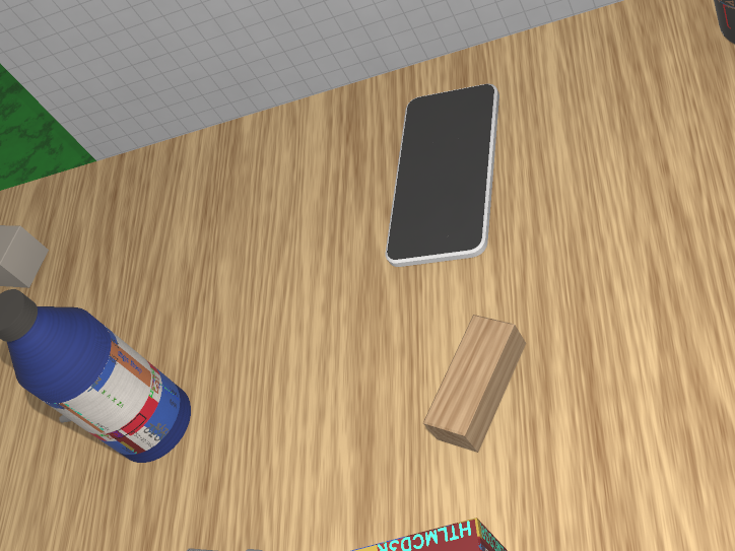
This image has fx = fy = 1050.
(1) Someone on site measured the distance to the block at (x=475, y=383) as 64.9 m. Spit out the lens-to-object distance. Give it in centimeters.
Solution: I think there's been a mix-up: it looks like 64.9 cm, not 64.9 m.
